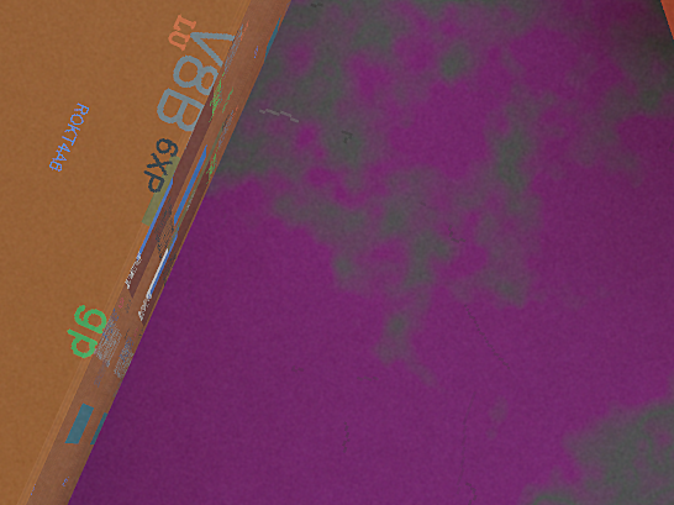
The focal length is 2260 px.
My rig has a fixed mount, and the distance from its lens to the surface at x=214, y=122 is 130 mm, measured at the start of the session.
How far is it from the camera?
130 mm
